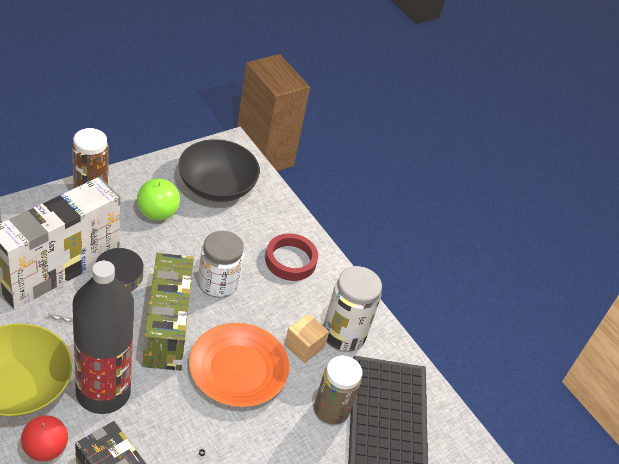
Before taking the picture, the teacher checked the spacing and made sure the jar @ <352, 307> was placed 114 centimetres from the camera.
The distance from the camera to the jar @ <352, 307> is 114 centimetres.
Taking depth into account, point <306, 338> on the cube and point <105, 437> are 29 centimetres apart.
